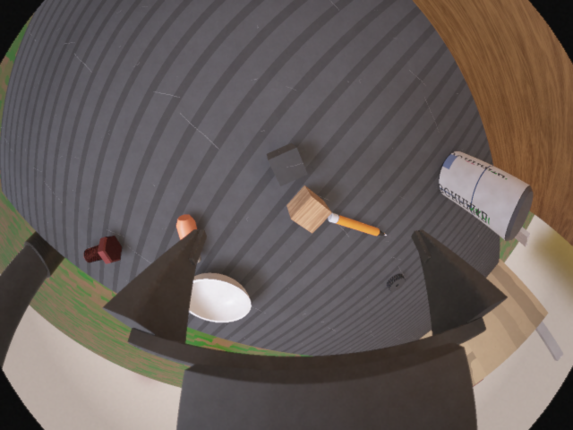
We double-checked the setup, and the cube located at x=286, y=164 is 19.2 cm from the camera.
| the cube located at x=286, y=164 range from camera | 19.2 cm |
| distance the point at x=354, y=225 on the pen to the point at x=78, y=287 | 271.5 cm |
